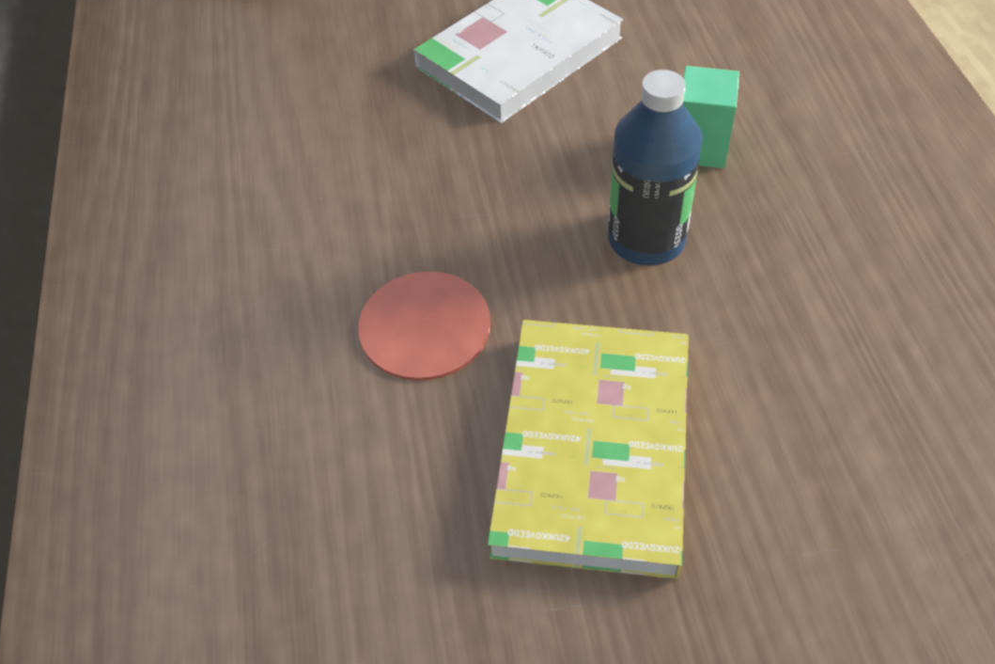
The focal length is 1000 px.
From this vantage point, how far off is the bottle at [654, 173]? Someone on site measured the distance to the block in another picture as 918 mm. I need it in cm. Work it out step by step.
Real size ≈ 6.2 cm
Edges: (613, 163), (696, 172)
Apparent size = √((696 - 613)² + (172 - 163)²) = 83 px
Depth = focal length × real size / apparent size = 1000 × 6.2 / 83 = 74.7 cm
